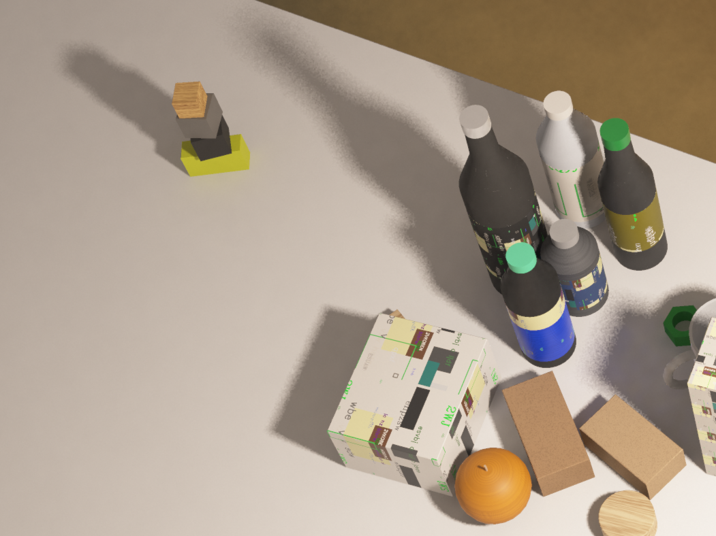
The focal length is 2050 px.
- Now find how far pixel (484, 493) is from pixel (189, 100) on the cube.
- 2 feet
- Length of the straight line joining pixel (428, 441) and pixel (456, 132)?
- That's roughly 1.5 feet.
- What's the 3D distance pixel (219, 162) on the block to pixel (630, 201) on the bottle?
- About 1.8 feet, straight-line.
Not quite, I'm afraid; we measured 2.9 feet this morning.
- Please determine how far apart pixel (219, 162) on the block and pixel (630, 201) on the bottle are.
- No need to estimate: it's 2.9 feet.
